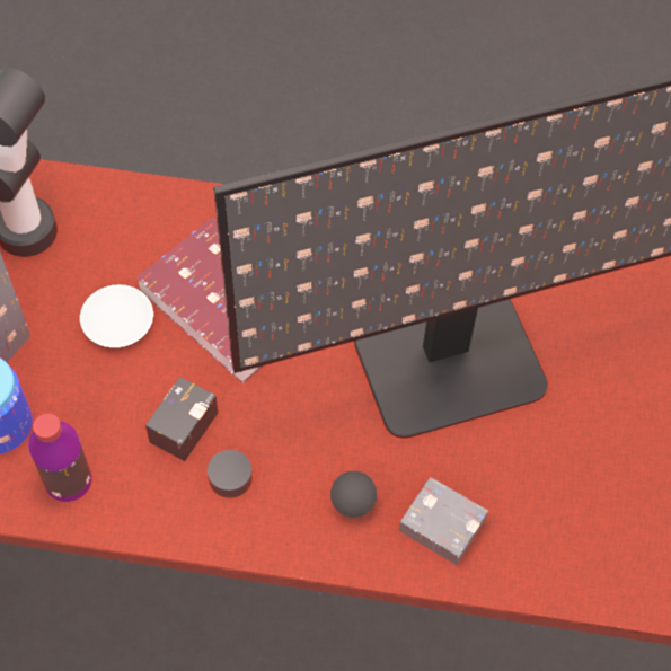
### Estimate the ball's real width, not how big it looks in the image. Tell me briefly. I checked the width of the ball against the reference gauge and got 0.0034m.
It looks closer to 0.05m, so I'd double-check that 0.0034m.

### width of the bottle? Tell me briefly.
It's about 0.05m across.

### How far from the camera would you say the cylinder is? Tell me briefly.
Its depth is about 1.59m.

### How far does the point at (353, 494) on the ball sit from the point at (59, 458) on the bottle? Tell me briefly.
Straight line: 0.35m.

